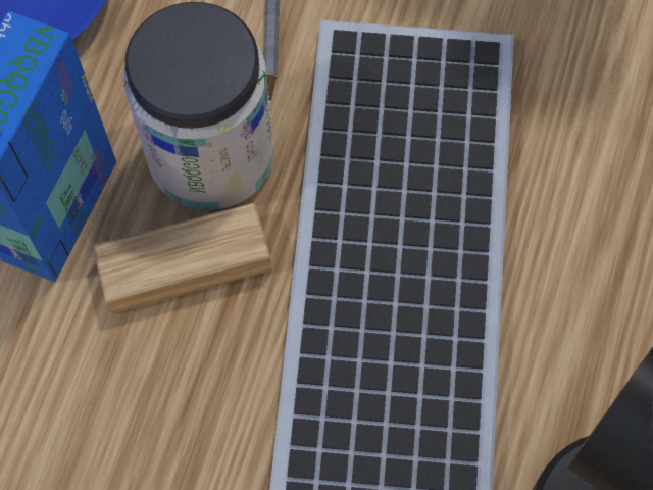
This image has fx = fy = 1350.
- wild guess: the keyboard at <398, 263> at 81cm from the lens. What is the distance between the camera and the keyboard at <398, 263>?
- 84cm
